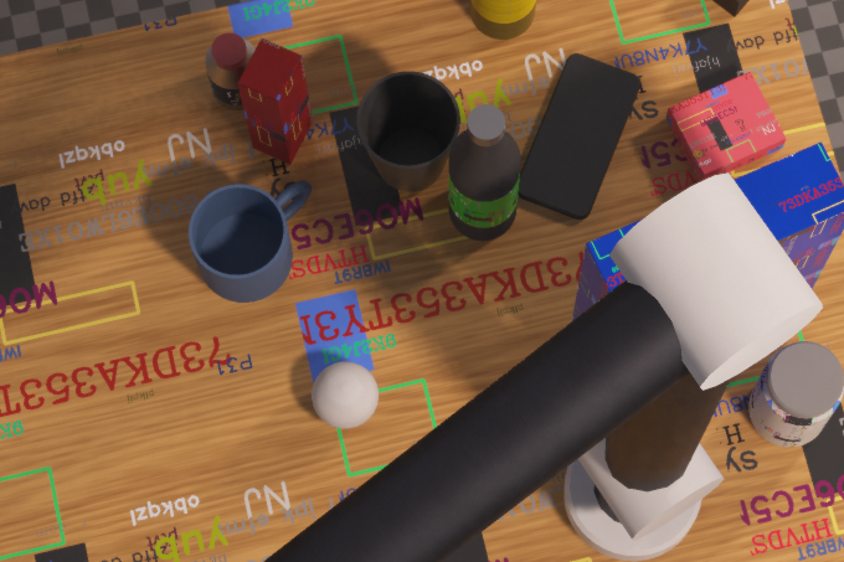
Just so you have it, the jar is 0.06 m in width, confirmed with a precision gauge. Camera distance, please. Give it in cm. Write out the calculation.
Real size ≈ 6.0 cm (as stated)
Edges: (762, 371), (830, 416)
Size in the image = √((830 - 762)² + (416 - 371)²) = 82 px
Focal length ≈ 2450 px
Distance = focal length × real size / size in the image = 2450 × 6.0 / 82 = 179.3 cm
